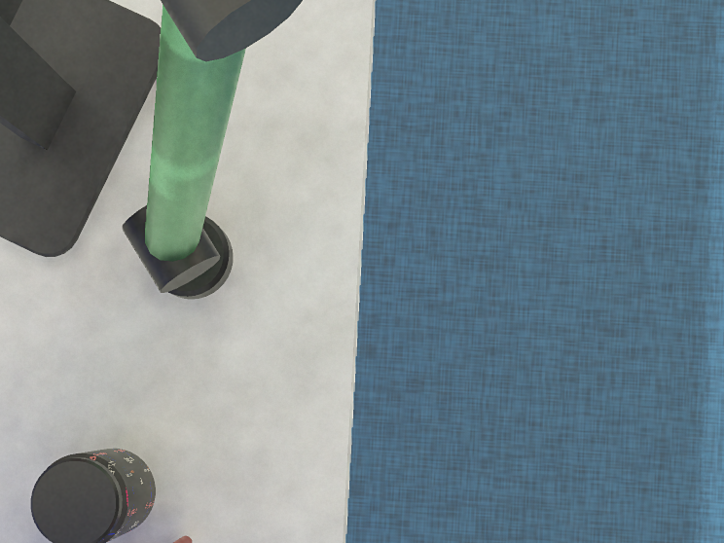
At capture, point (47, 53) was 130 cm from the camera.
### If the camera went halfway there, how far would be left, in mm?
650 mm

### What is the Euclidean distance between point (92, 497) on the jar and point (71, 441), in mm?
178 mm

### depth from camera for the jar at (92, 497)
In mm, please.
1105 mm

